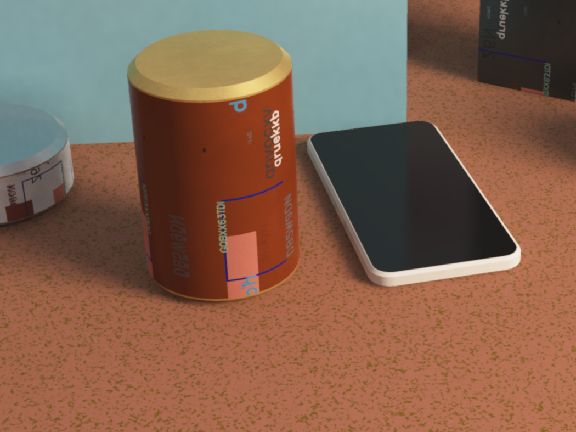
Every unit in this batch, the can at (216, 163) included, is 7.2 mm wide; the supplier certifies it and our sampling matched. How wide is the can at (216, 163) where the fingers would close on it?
7.2 mm can't be right. It looks like about 7.2 cm.
